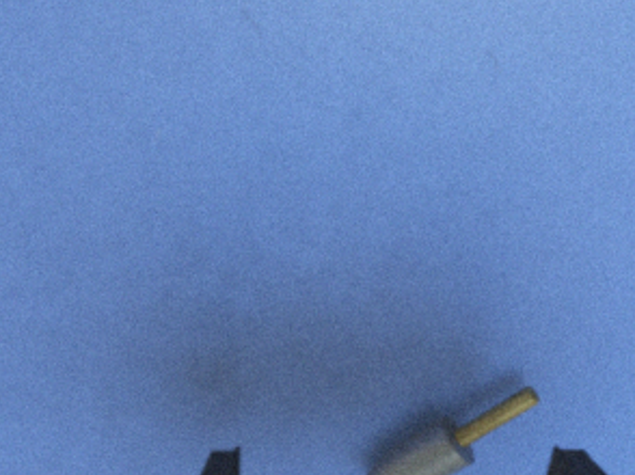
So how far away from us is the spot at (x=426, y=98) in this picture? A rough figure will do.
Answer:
I'd say 0.14 m.
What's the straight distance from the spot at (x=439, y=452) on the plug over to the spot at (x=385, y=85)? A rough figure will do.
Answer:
Just about 0.07 m.
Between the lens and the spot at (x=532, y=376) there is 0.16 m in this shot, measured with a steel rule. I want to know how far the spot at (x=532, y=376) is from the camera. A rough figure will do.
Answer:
Using the given value, 0.16 m.
